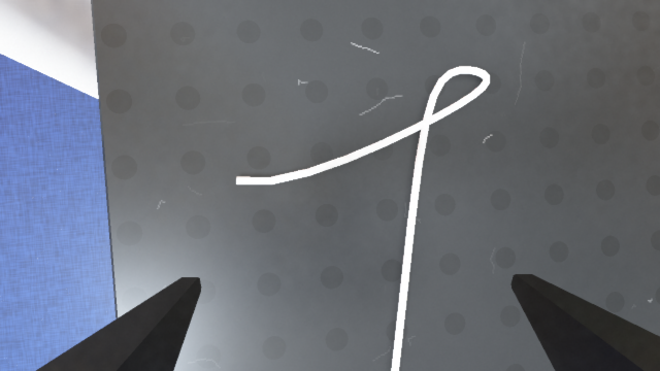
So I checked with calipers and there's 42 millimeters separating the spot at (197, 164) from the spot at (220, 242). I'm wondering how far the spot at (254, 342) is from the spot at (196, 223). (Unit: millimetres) Straight line: 69 millimeters.
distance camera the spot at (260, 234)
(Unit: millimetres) The camera is 175 millimeters from the spot at (260, 234).
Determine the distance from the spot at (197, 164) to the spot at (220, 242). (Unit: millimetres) Straight line: 42 millimeters.
